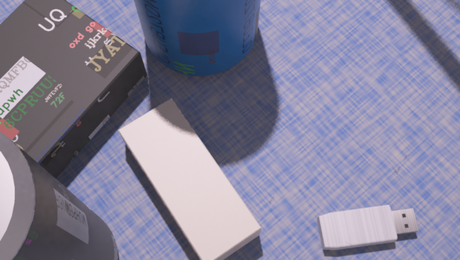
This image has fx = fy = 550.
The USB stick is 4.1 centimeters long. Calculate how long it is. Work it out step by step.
Actual span = 4.1 cm (as stated)
No estimate is needed, so the answer is 4.1 cm.
